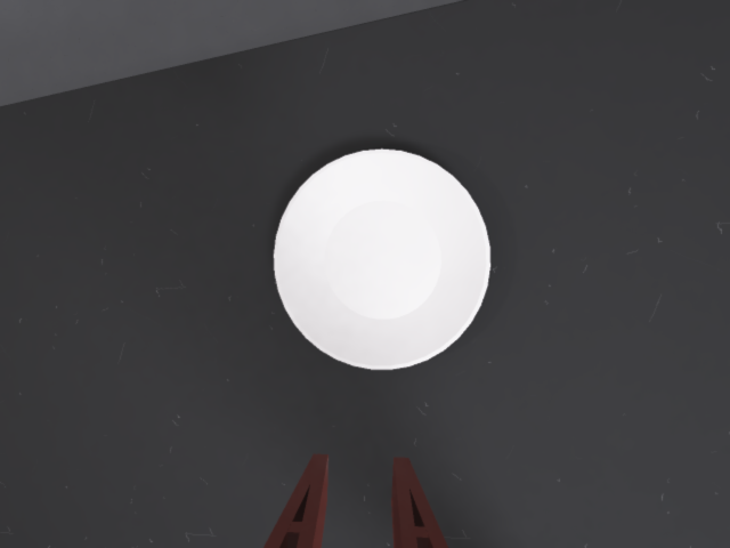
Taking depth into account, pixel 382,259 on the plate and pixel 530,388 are 166 mm apart.
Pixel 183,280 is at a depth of 465 mm.
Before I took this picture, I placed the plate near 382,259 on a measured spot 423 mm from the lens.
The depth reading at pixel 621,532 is 393 mm.
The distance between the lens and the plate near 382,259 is 423 mm.
